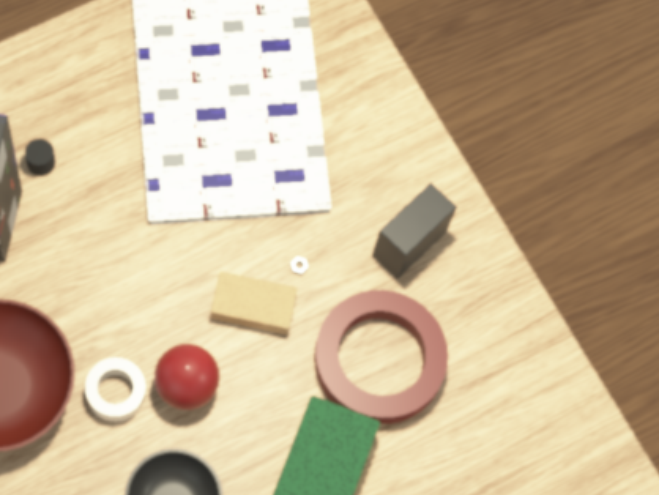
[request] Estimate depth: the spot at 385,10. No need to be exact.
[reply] 2.7 m
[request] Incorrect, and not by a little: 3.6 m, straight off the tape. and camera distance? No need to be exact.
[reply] 3.6 m
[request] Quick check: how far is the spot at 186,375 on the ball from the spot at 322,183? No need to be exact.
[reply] 0.3 m
